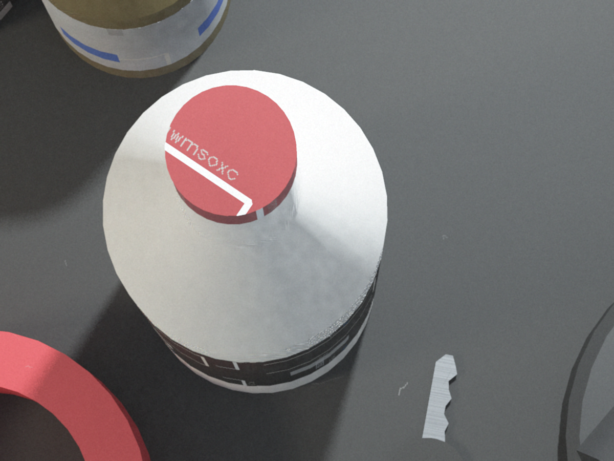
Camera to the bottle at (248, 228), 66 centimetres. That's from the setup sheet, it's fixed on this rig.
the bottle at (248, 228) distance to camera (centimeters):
66
